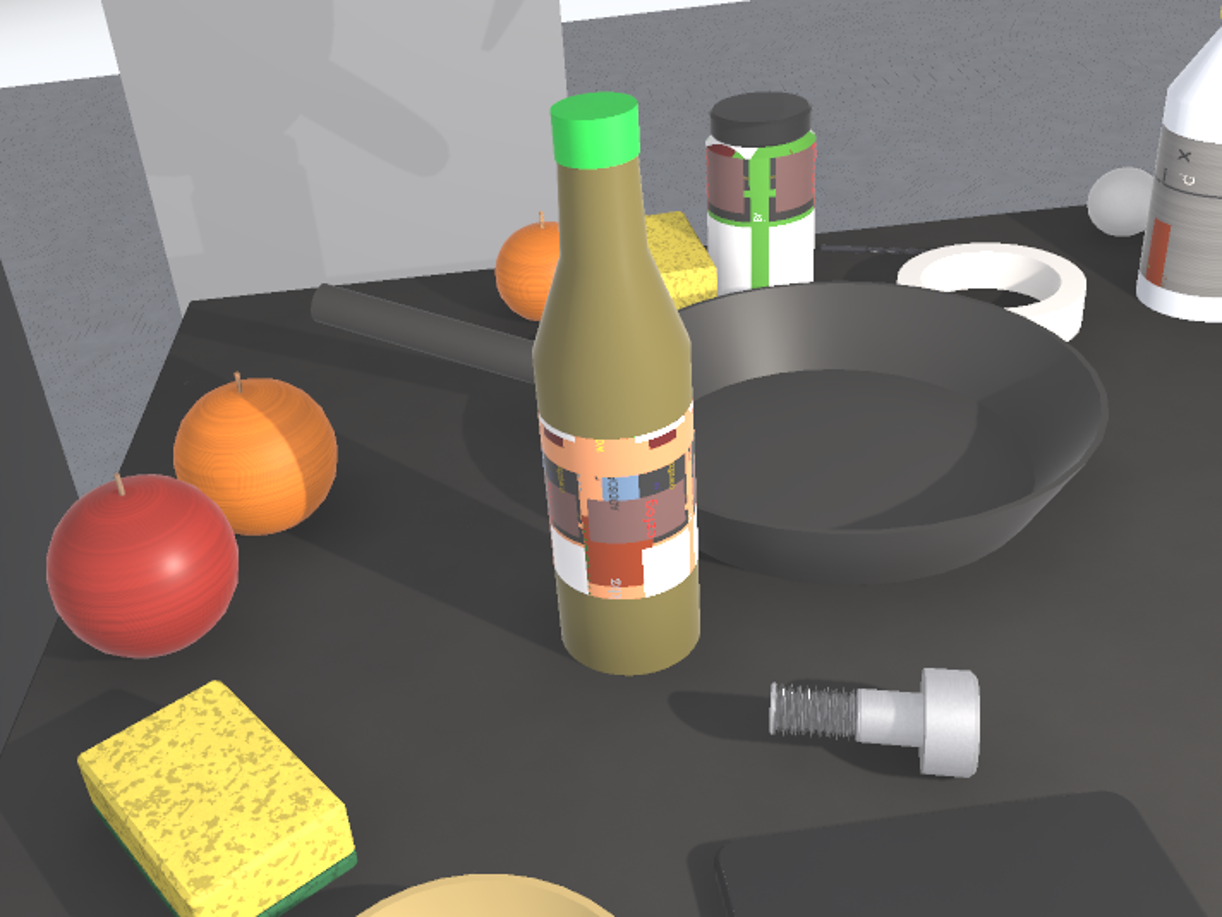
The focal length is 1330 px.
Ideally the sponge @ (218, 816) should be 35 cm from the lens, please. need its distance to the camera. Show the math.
Real span ~ 6.5 cm
Edge pixels: (140, 868), (292, 753)
Span in the image = sqrt((292 - 140)**2 + (868 - 753)**2) = 191 px
Depth = focal length * real span / span in the image = 1330 * 6.5 / 191 = 45.3 cm
